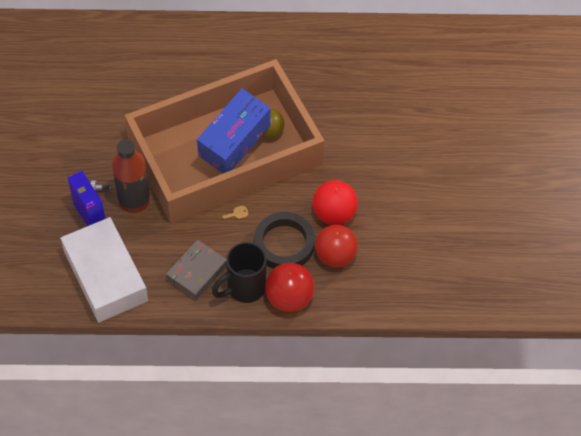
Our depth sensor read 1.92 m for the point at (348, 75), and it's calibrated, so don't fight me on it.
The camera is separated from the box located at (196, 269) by 1.73 m.
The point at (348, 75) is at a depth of 1.92 m.
